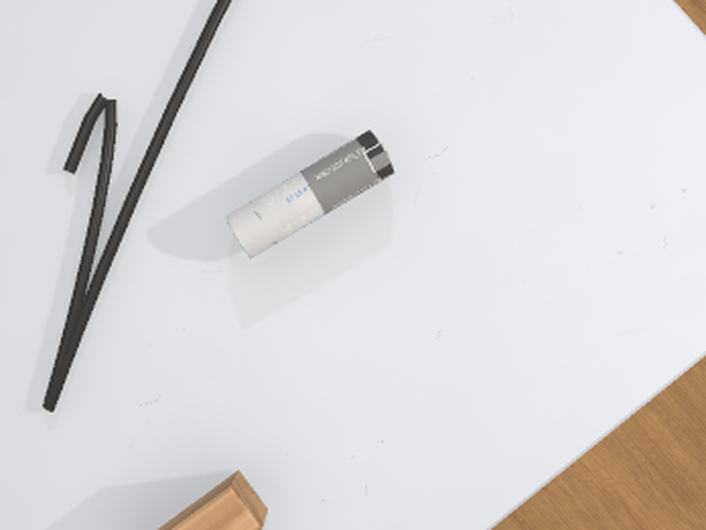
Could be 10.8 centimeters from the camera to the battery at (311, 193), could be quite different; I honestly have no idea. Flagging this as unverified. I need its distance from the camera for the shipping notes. 34.6 centimeters
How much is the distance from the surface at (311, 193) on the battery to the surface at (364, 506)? 13.7 centimeters
